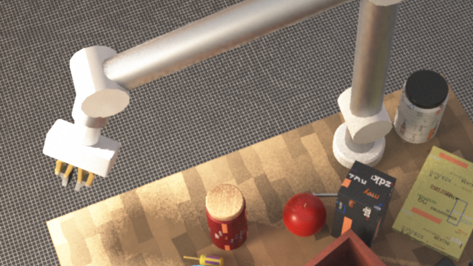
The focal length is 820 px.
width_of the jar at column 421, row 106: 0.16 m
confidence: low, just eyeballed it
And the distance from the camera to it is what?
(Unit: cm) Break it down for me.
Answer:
Physical size ≈ 8.3 cm
Edge pixels: (400, 100), (442, 112)
Size in pixels = √((442 - 400)² + (112 - 100)²) = 44 px
Distance = focal length × physical size / size in pixels = 820 × 8.3 / 44 = 154.7 cm
